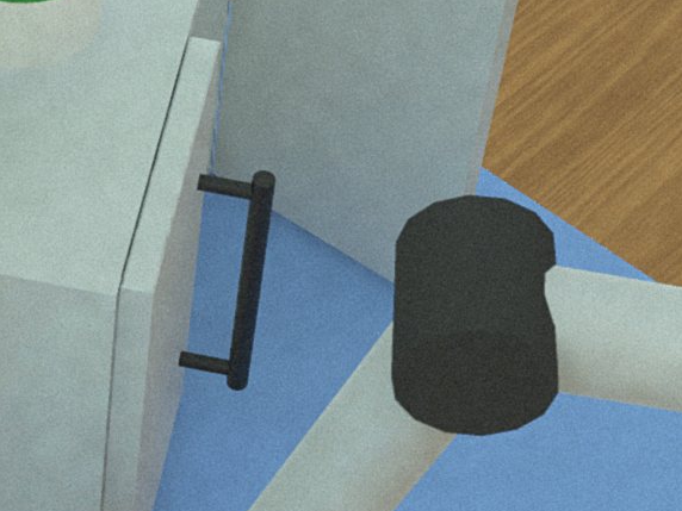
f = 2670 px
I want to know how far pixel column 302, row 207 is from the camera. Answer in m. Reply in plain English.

The camera is 1.47 m from pixel column 302, row 207.

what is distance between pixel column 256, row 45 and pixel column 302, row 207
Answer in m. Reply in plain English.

approx 0.11 m

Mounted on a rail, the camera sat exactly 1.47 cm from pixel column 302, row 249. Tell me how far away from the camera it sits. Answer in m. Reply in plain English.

It looks closer to 1.47 m, so I'd double-check that 1.47 cm.

